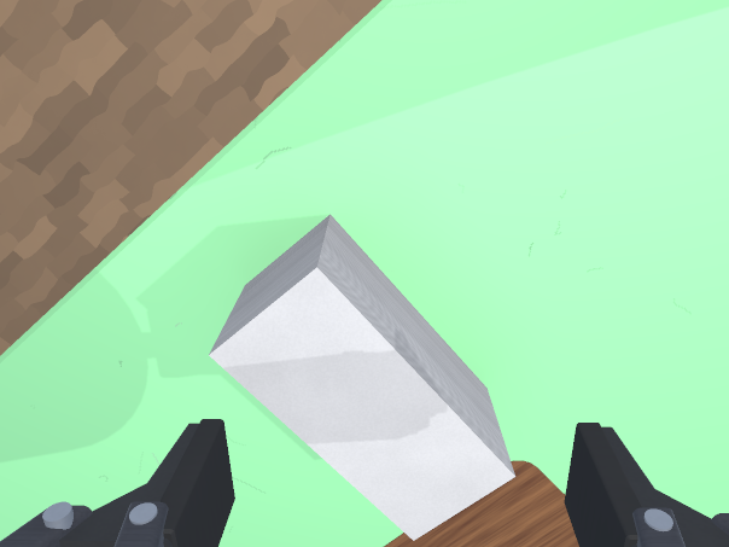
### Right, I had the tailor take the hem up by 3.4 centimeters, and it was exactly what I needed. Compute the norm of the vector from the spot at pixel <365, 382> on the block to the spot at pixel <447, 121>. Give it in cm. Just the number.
8.8

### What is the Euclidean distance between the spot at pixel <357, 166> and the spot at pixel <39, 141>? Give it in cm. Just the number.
74.9

